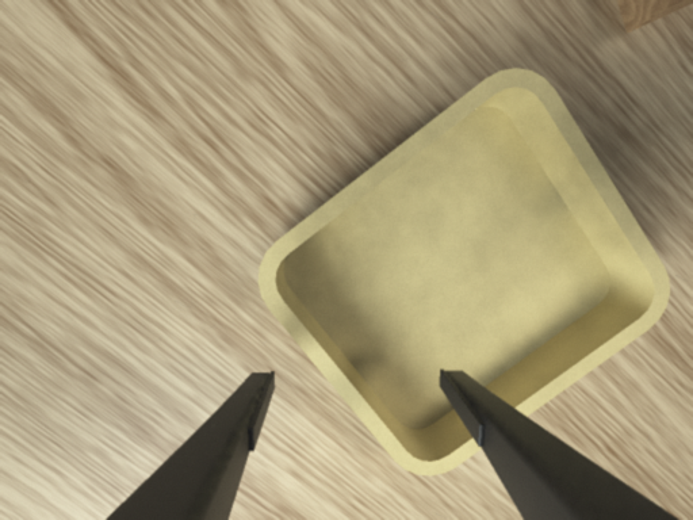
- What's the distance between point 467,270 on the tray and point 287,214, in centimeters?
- 8 cm
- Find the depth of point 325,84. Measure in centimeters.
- 14 cm
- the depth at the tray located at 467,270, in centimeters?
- 15 cm
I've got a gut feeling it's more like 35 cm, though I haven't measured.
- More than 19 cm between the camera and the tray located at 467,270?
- no
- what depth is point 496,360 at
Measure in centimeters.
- 15 cm
